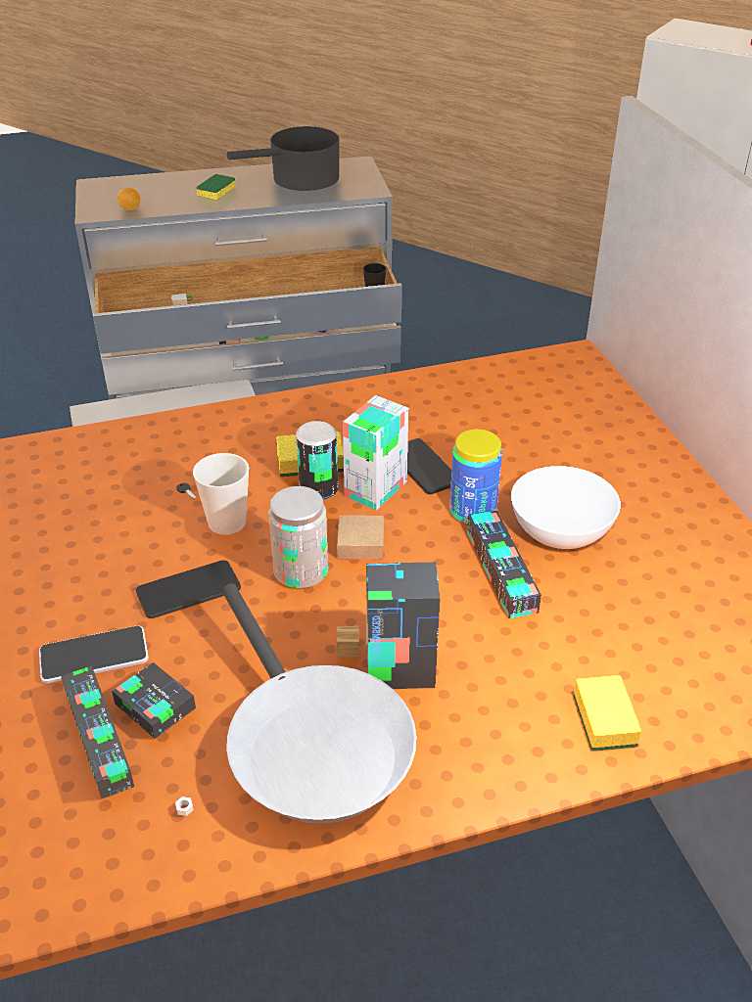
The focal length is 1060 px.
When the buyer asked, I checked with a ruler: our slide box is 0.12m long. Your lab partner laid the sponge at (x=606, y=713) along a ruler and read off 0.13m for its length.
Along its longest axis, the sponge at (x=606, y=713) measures 0.13m.
